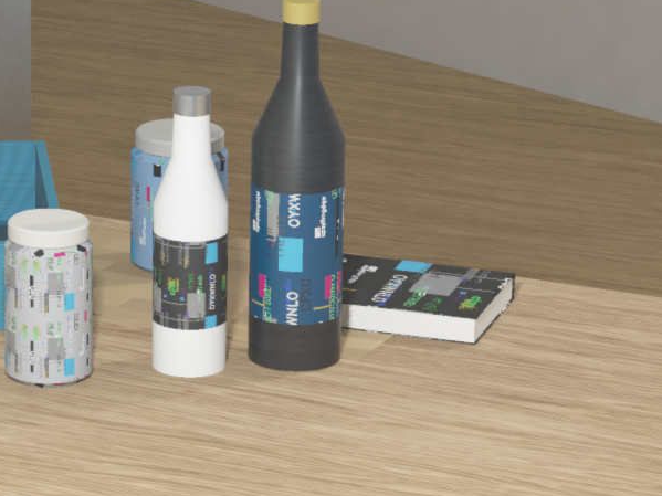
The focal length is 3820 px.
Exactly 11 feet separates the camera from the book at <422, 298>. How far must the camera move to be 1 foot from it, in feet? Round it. 10 feet.
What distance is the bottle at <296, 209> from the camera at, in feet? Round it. Approx. 10 feet.
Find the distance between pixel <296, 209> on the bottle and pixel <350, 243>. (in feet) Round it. Approx. 11 feet.
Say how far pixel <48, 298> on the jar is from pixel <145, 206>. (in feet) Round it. Approx. 1 foot.
